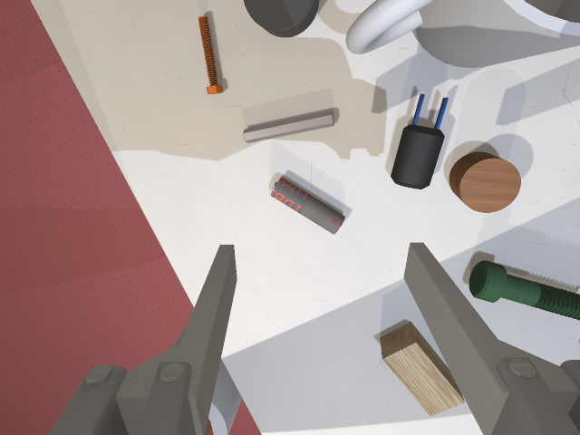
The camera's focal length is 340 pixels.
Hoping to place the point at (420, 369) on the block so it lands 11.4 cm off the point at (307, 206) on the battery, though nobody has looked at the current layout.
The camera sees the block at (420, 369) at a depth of 23.7 cm.
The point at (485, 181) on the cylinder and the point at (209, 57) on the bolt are 17.6 cm apart.
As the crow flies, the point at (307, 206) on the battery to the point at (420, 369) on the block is 13.7 cm.
